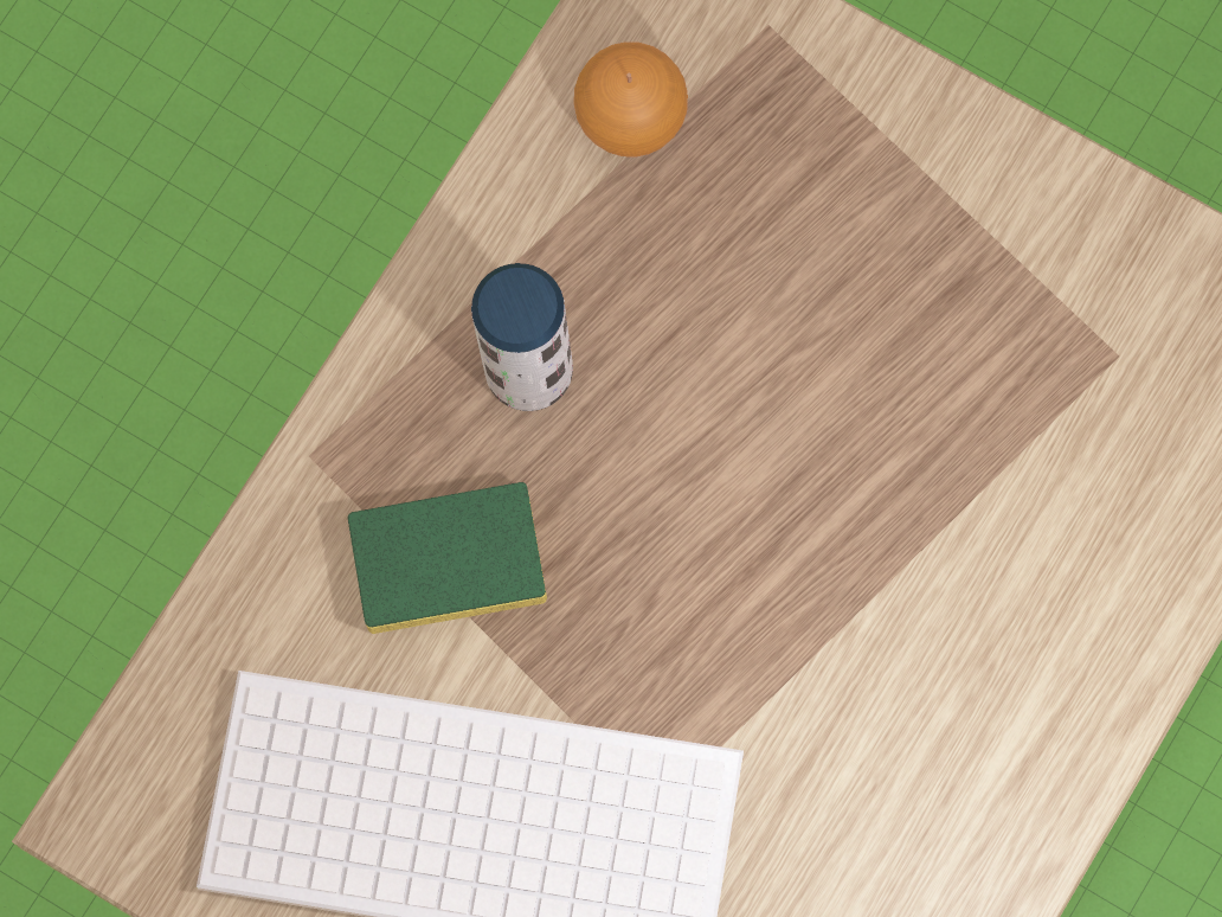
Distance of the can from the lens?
Roughly 6.9 feet
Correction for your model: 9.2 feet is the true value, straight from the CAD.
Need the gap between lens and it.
9.2 feet
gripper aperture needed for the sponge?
Roughly 0.3 feet
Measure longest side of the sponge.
Roughly 0.5 feet
